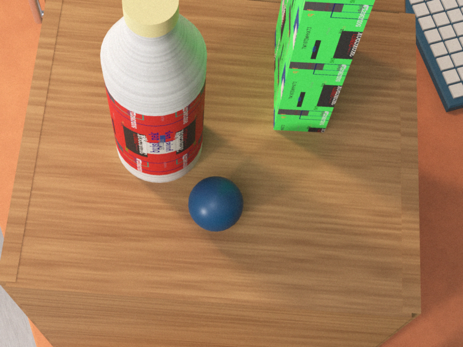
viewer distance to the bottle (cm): 47.2
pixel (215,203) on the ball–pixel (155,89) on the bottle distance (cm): 11.3
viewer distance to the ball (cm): 55.6
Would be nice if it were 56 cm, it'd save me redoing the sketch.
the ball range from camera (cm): 55.6
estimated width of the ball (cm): 3.8
